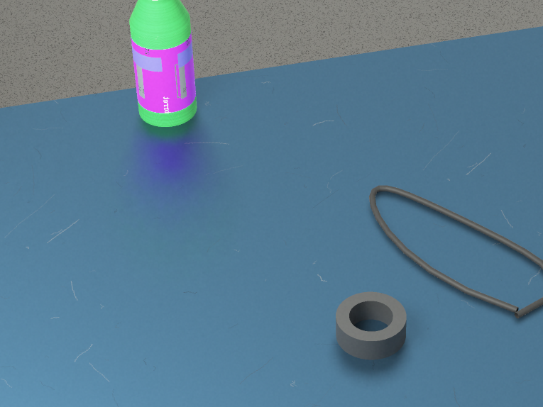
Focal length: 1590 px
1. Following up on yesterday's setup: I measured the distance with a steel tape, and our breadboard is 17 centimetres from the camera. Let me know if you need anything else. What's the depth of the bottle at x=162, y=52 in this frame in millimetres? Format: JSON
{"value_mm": 1326}
